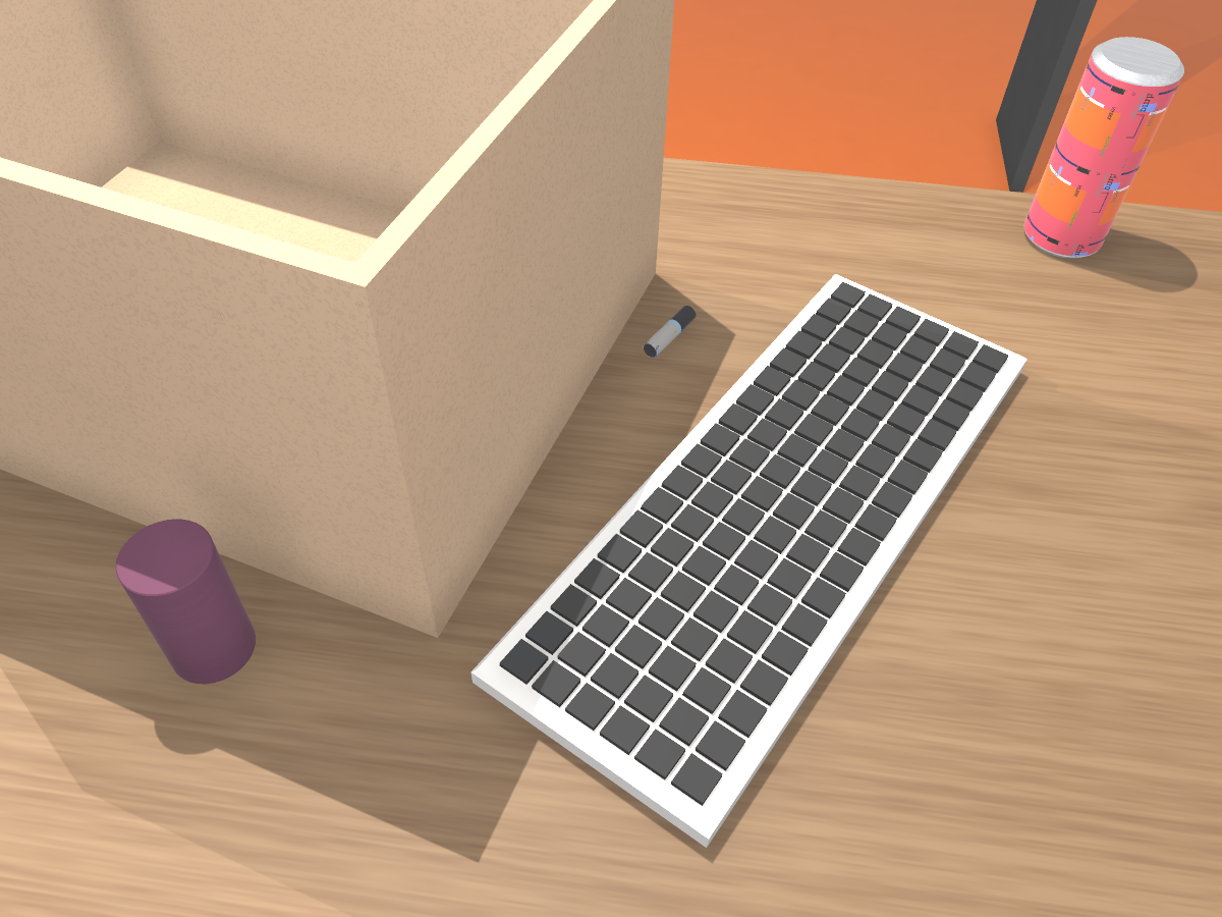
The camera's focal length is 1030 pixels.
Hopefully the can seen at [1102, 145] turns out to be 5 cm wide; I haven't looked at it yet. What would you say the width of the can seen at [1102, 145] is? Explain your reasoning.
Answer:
Depth ≈ 64.4 cm
Edge pixels: (1062, 129), (1140, 165)
Apparent size = √((1140 - 1062)² + (165 - 129)²) = 86 px
Actual size = depth × apparent size / focal length = 64.4 × 86 / 1030 = 5.4 cm
